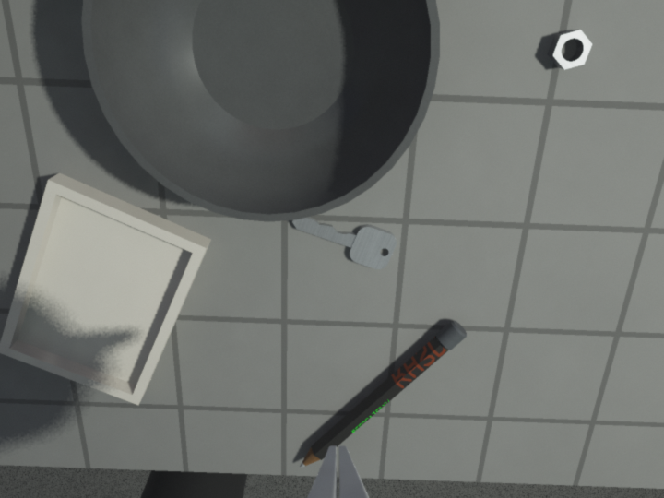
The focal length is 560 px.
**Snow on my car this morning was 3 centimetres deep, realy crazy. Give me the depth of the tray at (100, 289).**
26 centimetres

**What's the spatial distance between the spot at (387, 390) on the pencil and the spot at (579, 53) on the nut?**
17 centimetres

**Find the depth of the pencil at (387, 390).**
27 centimetres

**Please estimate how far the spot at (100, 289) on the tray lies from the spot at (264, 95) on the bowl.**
12 centimetres

